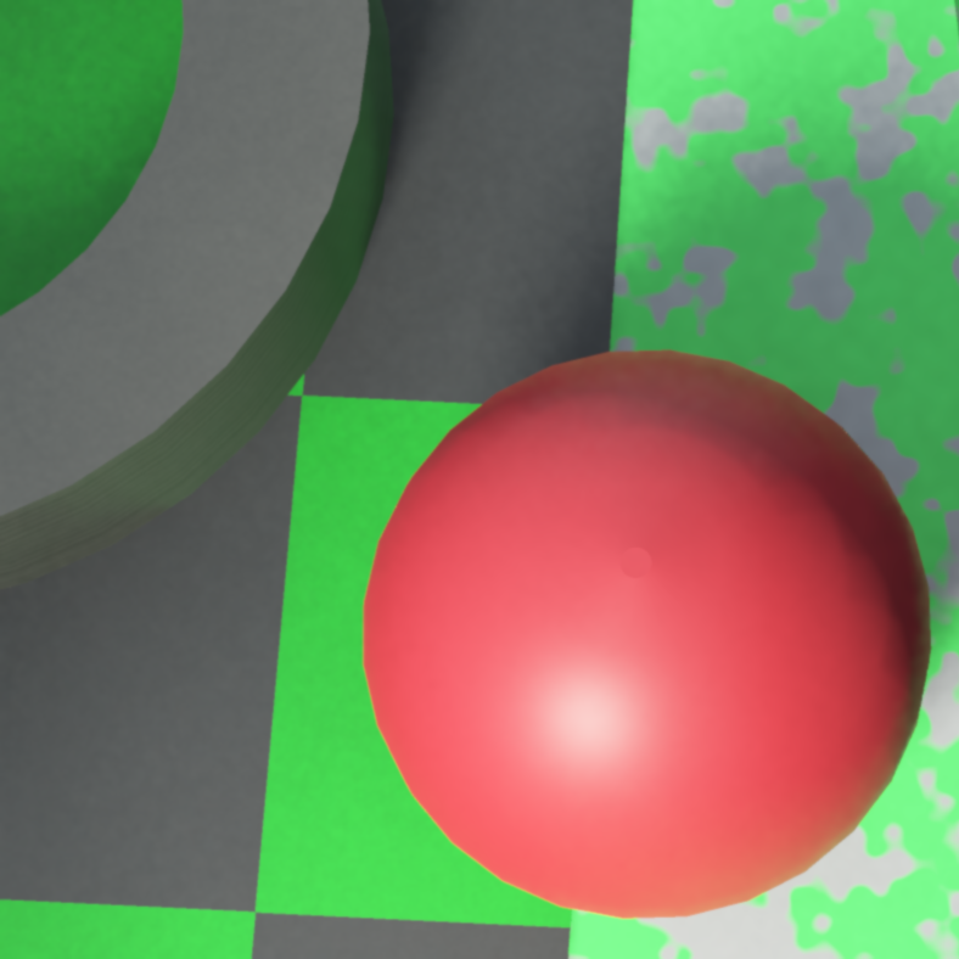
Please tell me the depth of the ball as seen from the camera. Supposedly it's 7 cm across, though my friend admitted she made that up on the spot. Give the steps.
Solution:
Actual span ~ 5.5 cm
Opposite edges: (364, 634), (930, 634)
Apparent span = 930 - 364 = 566 px
Focal length ~ 3760 px
Distance from the camera = focal length * actual span / apparent span = 3760 * 5.5 / 566 = 36.5 cm
